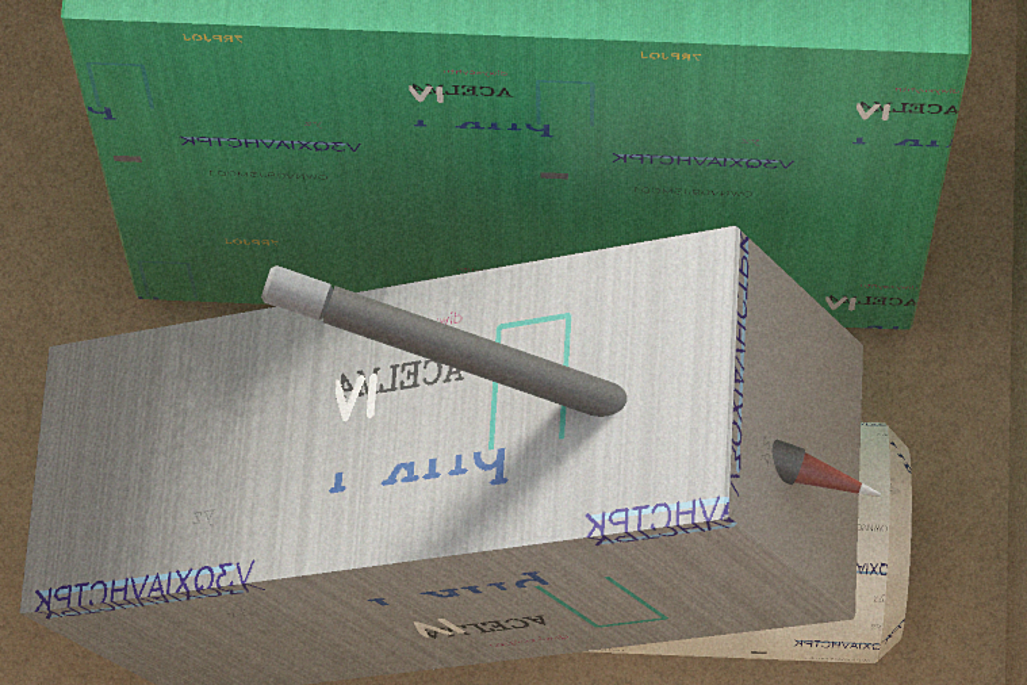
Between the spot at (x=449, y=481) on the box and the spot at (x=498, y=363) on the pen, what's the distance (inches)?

1.3 inches

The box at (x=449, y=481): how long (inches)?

7.9 inches

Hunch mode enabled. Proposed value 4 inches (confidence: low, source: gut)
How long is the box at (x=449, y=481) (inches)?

7.9 inches

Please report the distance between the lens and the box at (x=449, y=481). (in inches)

31.5 inches

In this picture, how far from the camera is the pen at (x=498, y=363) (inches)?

30.7 inches

